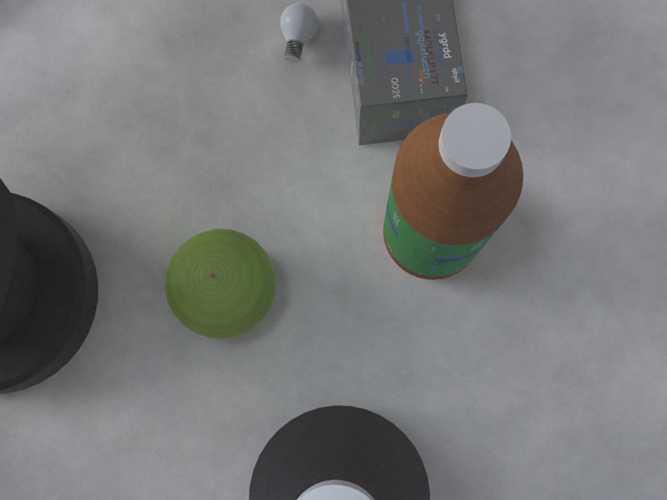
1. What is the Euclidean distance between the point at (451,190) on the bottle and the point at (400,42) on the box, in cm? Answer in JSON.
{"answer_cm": 15}
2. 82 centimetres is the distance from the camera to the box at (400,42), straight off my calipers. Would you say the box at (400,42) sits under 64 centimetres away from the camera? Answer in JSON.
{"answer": false}
